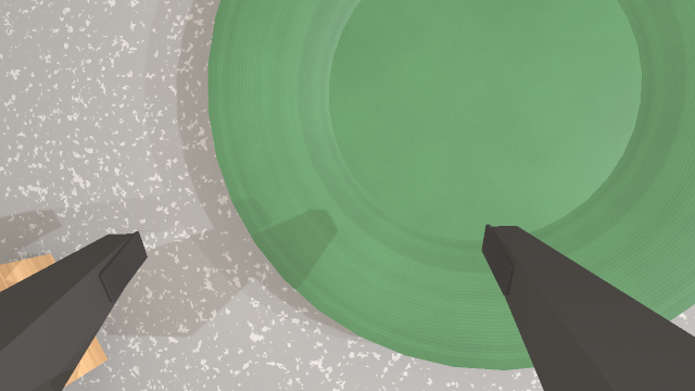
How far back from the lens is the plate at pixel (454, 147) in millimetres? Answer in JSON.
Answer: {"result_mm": 132}
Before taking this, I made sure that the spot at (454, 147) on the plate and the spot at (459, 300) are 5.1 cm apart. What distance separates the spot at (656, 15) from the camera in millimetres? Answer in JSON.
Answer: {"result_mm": 120}
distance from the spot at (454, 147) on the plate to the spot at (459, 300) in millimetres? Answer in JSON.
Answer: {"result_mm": 51}
